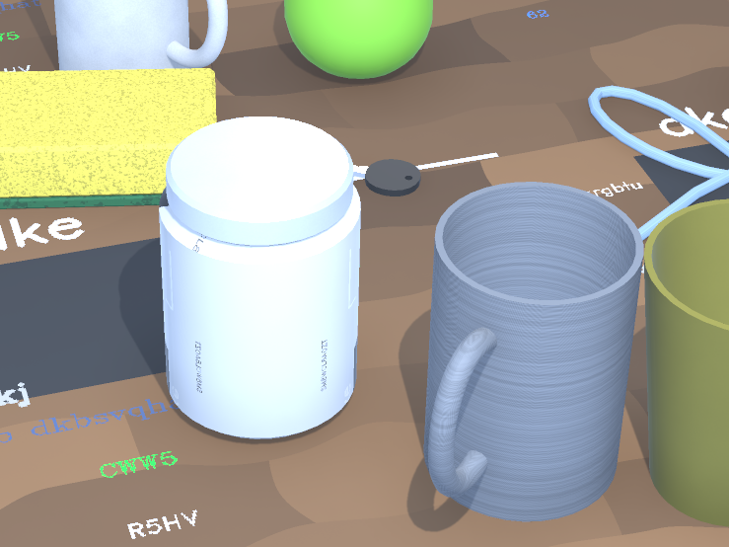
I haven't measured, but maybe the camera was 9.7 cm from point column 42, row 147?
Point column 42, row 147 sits 97.5 cm from the camera.
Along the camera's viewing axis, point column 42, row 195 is 99 cm out.
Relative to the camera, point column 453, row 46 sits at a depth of 113 cm.
